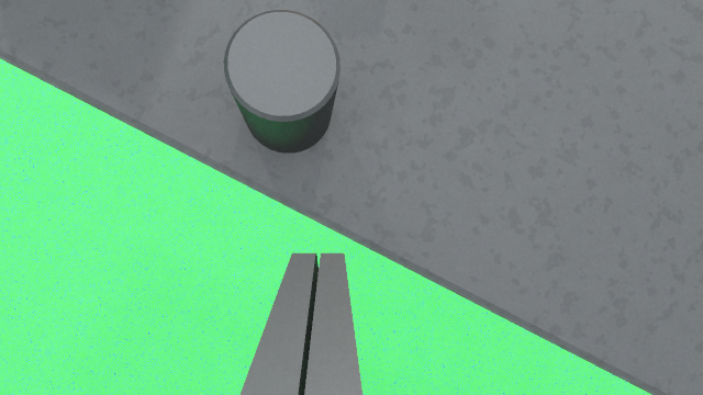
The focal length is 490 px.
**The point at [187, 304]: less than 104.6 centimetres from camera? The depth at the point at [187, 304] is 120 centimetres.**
no

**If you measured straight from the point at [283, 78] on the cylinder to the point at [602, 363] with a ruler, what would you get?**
23.2 centimetres

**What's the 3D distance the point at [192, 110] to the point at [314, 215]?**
8.7 centimetres

